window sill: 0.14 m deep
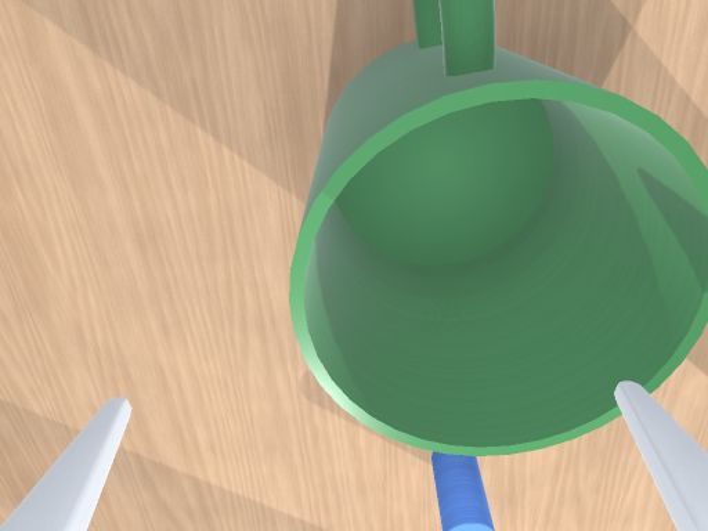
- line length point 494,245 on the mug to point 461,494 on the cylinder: 0.11 m.
